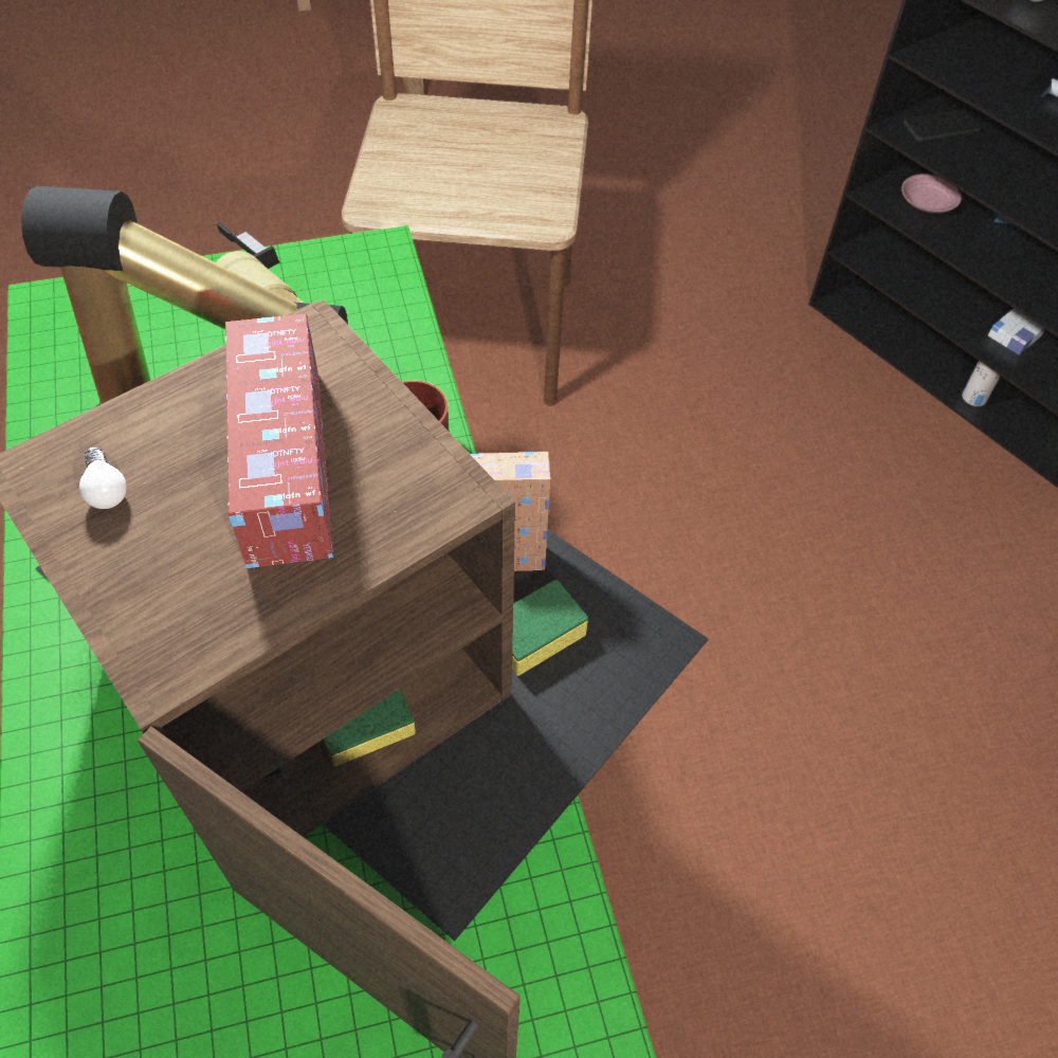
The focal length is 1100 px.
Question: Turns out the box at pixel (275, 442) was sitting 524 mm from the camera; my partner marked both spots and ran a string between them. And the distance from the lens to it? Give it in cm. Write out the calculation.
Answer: Depth = 52.4 cm (your figure)
There's nothing to calculate: the depth is 52.4 cm.
